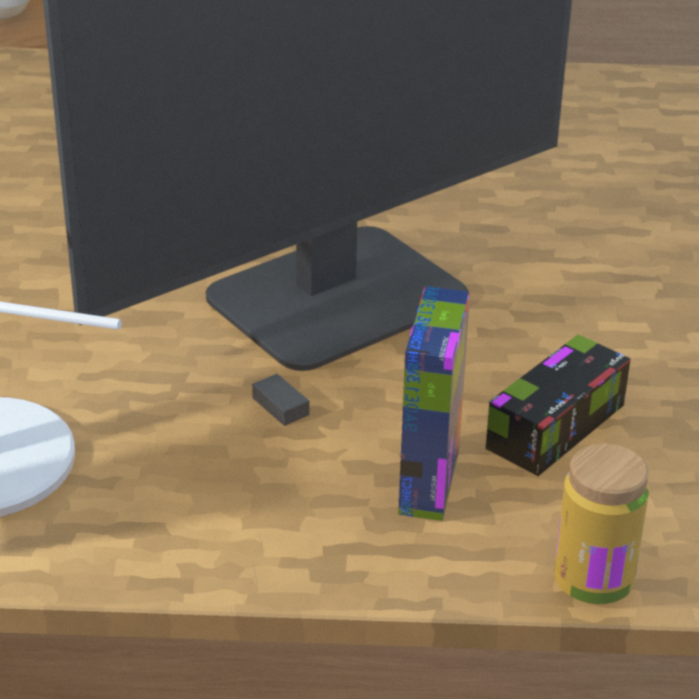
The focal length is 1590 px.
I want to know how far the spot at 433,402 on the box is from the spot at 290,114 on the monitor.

approximately 0.325m

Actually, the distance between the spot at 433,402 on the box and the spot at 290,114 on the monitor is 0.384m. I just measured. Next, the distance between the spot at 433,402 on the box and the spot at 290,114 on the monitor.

0.384m

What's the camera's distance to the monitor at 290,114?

approximately 1.655m

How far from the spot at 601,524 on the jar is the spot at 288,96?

approximately 0.564m

